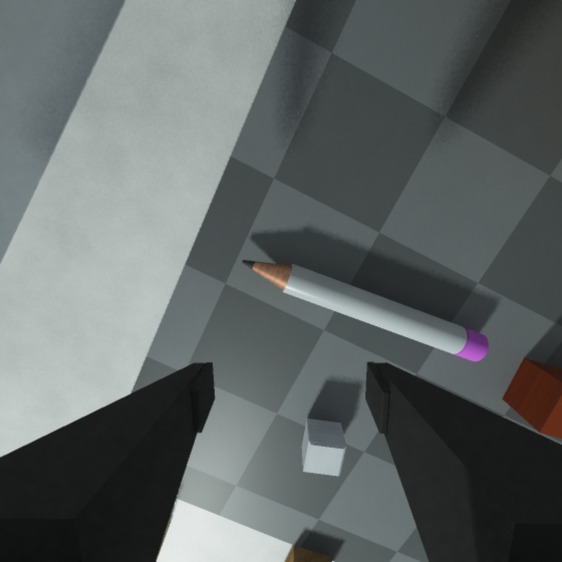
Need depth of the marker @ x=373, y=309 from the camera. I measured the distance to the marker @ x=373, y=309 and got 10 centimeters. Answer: 10 centimeters.
